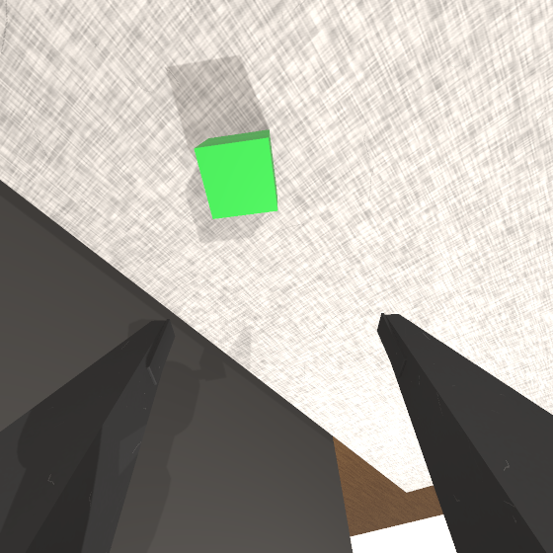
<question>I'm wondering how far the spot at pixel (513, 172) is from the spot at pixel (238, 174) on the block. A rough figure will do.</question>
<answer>They're about 8 inches apart.</answer>
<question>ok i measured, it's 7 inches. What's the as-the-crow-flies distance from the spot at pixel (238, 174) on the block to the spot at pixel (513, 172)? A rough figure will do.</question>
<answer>It comes to 7 inches.</answer>
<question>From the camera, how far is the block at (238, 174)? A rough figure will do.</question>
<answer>The camera is 6 inches from the block at (238, 174).</answer>
